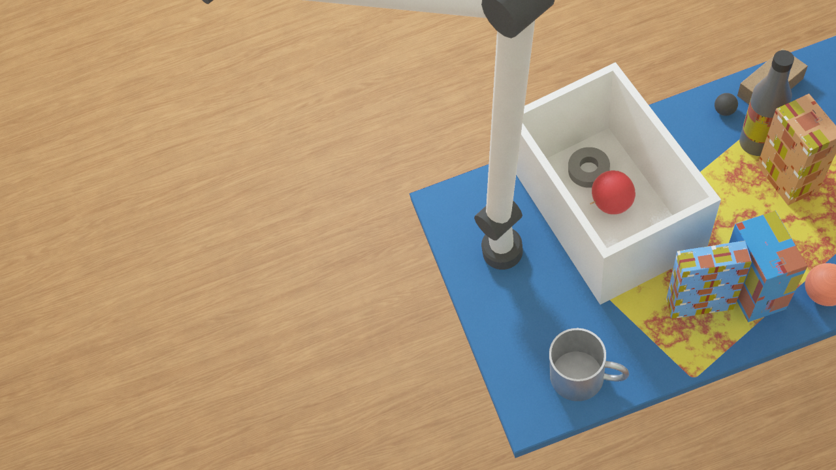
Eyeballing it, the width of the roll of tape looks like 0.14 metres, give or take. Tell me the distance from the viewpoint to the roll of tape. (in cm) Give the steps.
True size ≈ 7.6 cm
Edge pixels: (571, 179), (602, 151)
Size in the image = √((602 - 571)² + (179 - 151)²) = 42 px
Focal length ≈ 960 px
Depth = focal length · true size / size in the image = 960 · 7.6 / 42 = 173.7 cm
